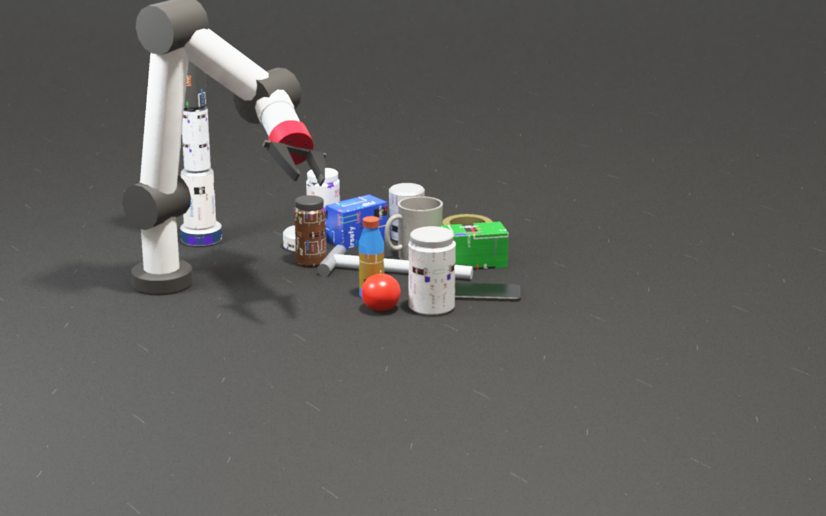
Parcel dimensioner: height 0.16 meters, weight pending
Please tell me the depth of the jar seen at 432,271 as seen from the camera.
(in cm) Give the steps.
Physical size ≈ 16.1 cm
Endpoints: (432, 227), (432, 315)
Size in pixels = 315 − 227 = 88 px
Focal length ≈ 1410 px
Distance = focal length × physical size / size in pixels = 1410 × 16.1 / 88 = 258.0 cm
